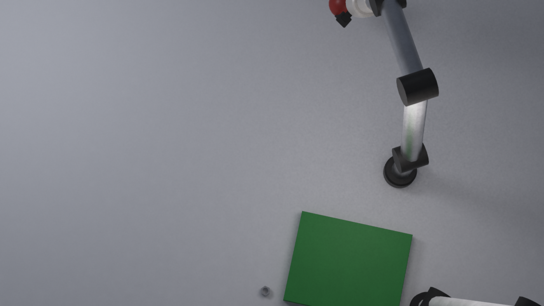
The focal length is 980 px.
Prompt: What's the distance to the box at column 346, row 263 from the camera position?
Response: 2.16 m.

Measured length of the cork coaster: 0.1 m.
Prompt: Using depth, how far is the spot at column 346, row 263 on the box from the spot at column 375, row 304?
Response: 0.11 m.

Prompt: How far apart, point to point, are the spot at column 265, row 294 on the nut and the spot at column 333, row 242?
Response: 0.19 m.

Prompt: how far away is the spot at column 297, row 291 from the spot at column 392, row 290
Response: 0.21 m.

